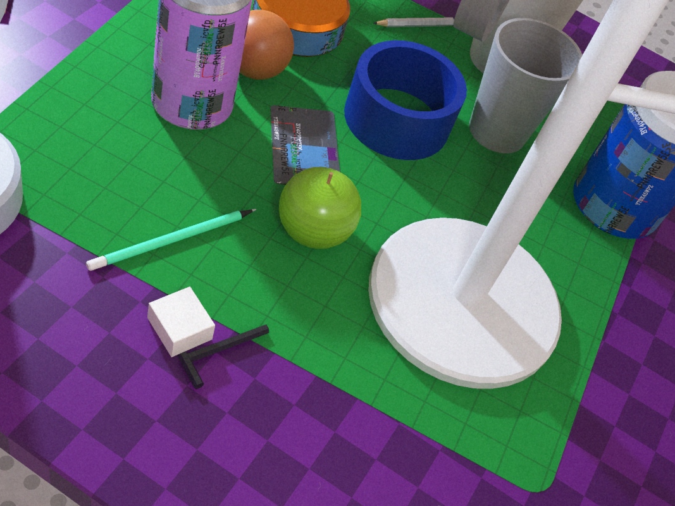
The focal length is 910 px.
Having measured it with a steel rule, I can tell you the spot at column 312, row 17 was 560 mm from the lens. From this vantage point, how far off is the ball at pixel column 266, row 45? Approximately 522 mm.
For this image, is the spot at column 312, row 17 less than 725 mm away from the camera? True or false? True.
